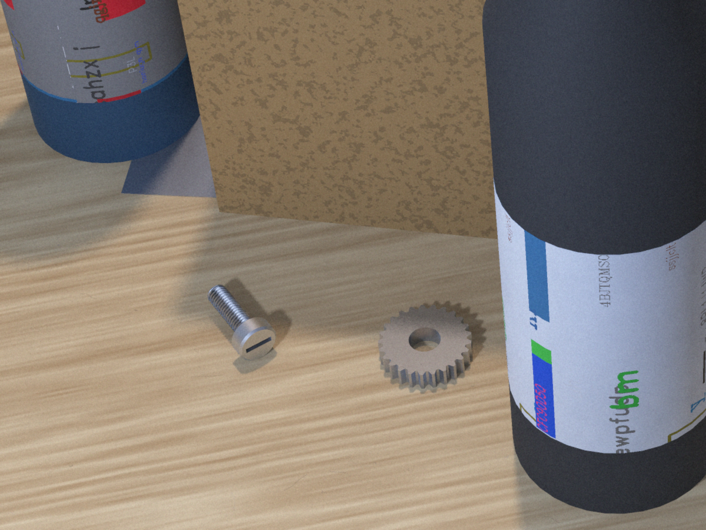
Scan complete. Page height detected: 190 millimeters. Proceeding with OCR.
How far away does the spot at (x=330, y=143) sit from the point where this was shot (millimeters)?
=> 1031 millimeters
